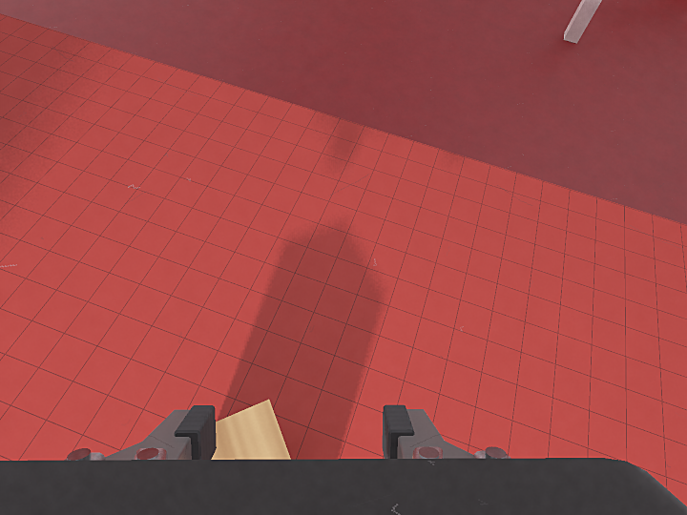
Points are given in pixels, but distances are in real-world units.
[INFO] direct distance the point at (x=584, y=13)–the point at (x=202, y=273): 2000 mm
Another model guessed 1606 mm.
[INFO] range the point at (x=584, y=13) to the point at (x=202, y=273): 2000 mm
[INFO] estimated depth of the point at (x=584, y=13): 1678 mm
